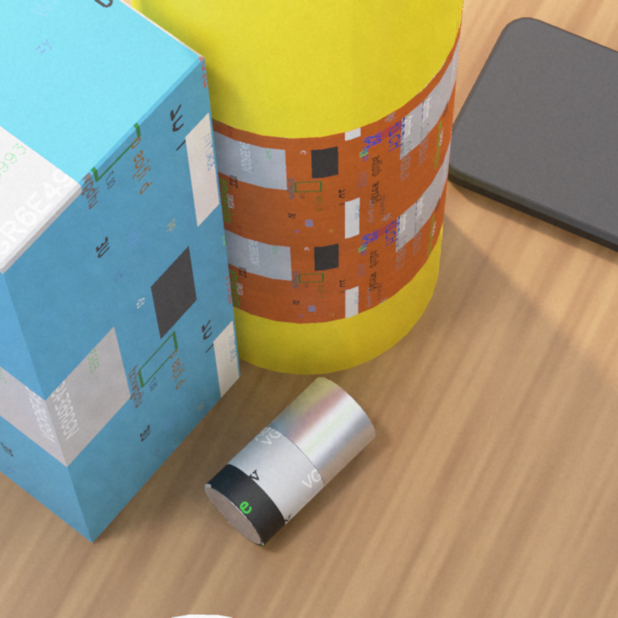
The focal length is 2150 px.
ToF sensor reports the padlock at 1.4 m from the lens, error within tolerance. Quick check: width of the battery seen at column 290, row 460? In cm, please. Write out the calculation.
Distance from the camera ≈ 66.1 cm
Endpoints: (262, 431), (319, 490)
Apparent size = √((319 − 262)² + (490 − 431)²) = 82 px
Real size = distance from the camera × apparent size ÷ focal length = 66.1 × 82 ÷ 2150 = 2.5 cm
